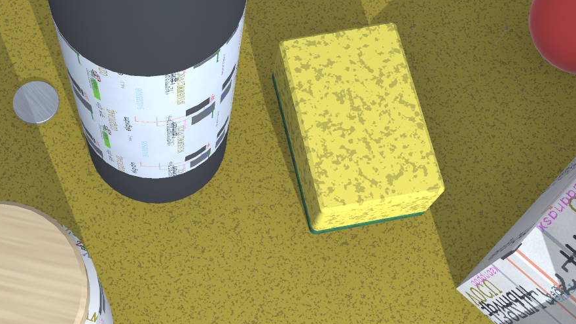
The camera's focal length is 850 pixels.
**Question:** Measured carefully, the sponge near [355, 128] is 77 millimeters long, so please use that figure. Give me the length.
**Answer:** 77 millimeters

